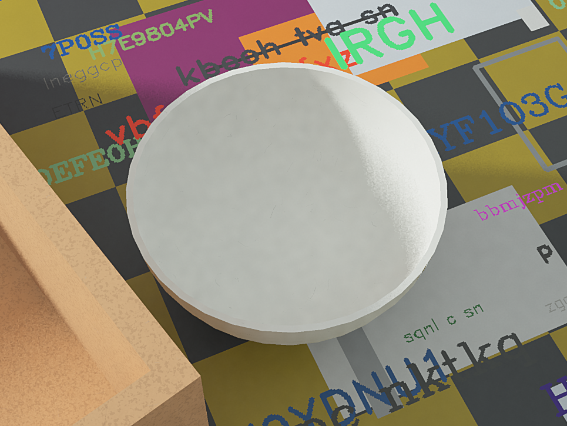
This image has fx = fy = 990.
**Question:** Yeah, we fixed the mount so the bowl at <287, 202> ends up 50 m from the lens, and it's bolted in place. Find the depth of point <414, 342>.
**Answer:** 46.2 cm

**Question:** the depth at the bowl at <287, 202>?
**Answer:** About 49.7 cm, going by the photo. Is 50 m a typo?

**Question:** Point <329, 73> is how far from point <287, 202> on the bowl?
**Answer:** 6.9 cm

